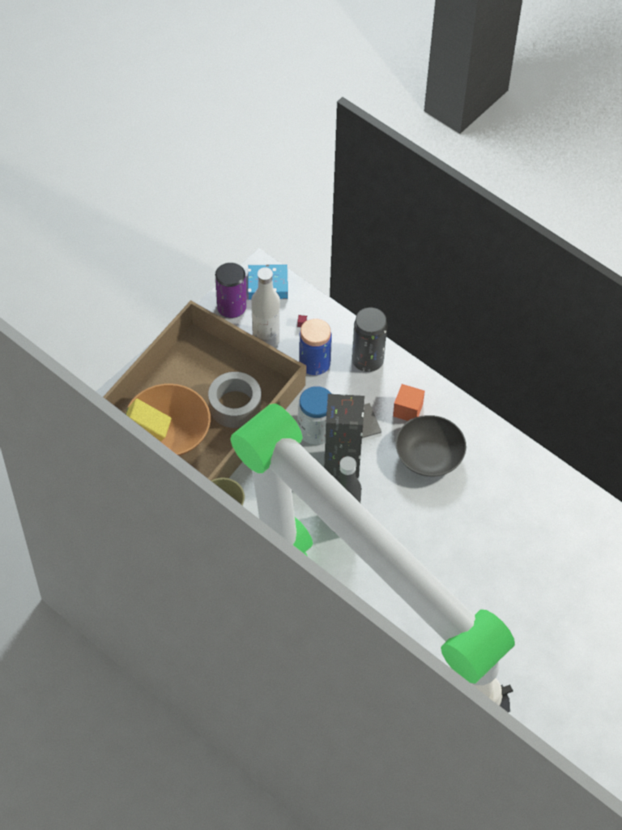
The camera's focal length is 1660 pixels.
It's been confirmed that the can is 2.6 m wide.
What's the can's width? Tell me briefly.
It looks closer to 0.06 m, so I'd double-check that 2.6 m.
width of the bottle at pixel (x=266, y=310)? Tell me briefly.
Approximately 0.06 m.
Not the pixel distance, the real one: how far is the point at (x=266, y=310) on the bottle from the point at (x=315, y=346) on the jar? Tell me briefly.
I get 0.13 m.
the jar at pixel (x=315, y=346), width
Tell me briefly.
Maybe 0.07 m.
